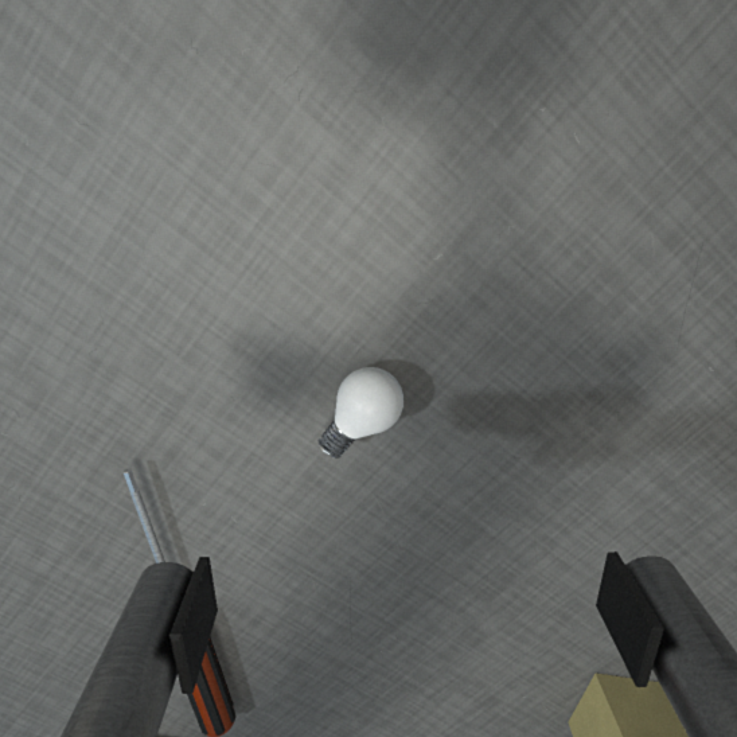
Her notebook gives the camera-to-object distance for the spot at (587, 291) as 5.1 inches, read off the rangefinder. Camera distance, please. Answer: 5.1 inches.
